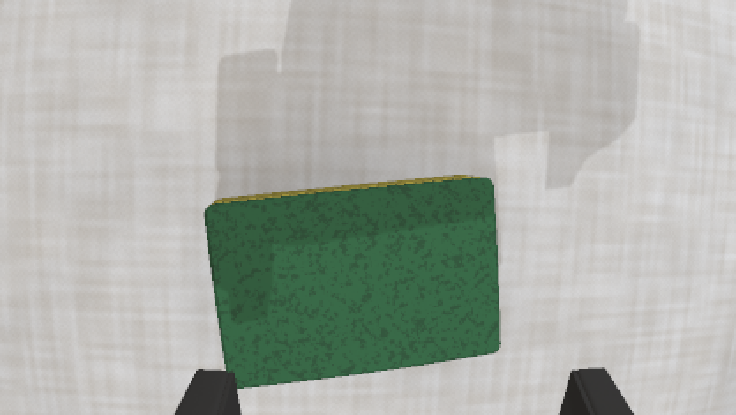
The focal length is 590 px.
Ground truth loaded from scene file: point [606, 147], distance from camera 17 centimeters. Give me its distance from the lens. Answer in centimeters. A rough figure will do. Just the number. 17
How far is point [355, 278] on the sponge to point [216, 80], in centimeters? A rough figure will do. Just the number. 6
